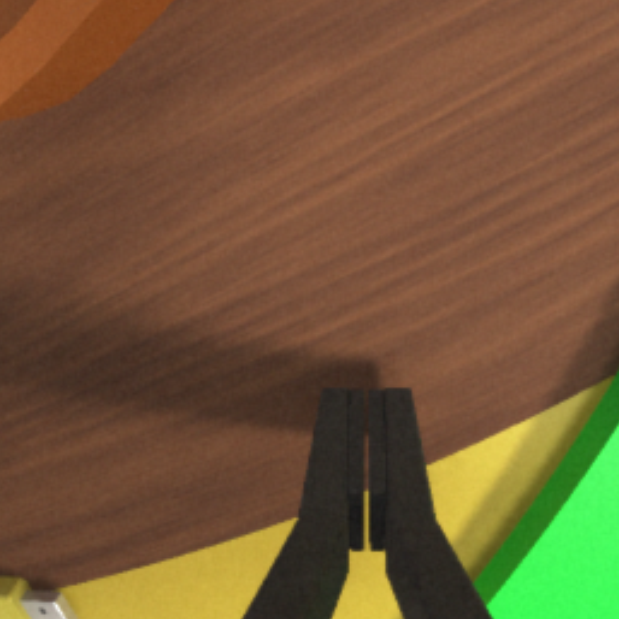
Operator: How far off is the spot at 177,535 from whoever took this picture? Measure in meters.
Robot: about 0.145 m
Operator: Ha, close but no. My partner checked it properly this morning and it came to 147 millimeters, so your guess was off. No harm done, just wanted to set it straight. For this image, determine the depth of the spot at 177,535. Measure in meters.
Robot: 0.147 m
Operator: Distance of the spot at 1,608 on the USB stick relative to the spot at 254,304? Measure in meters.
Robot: about 0.116 m
